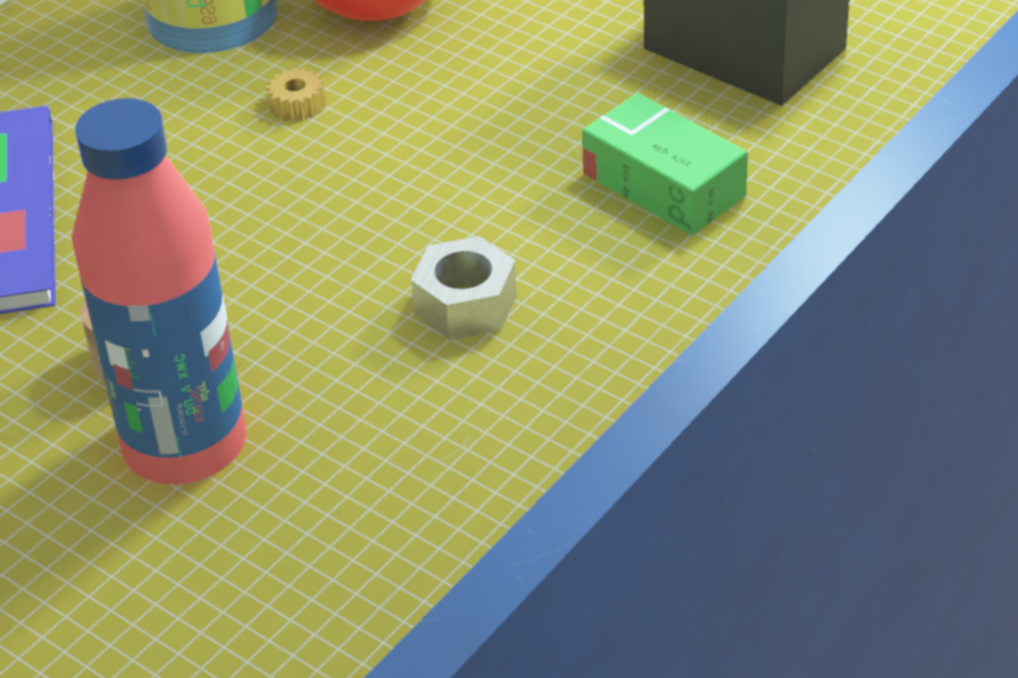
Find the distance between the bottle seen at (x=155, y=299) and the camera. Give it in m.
0.746
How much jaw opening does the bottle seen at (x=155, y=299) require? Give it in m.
0.048
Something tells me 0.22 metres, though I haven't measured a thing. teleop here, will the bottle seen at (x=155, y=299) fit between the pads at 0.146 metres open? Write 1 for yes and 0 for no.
1
